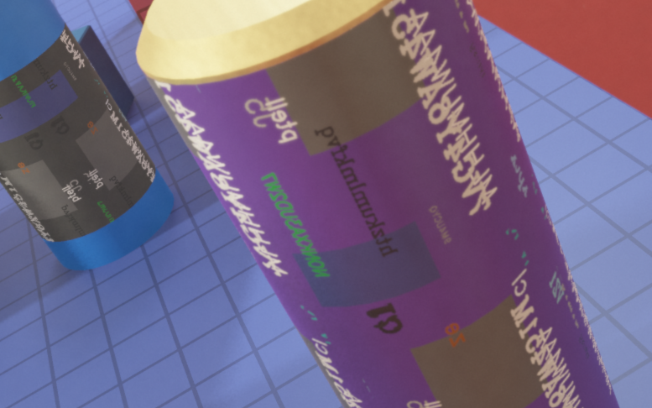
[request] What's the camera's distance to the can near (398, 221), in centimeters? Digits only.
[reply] 16
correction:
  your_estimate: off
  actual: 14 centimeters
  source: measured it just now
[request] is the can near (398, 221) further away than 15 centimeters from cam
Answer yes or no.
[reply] no
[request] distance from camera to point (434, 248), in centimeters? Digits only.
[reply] 14
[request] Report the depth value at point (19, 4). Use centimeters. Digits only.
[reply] 31
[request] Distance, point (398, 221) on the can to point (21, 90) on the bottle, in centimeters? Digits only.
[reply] 21
